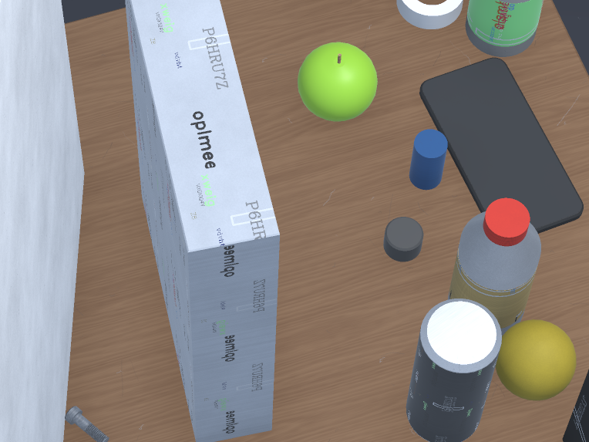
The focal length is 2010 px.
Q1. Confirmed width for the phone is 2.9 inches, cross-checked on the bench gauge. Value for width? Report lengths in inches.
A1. 2.9

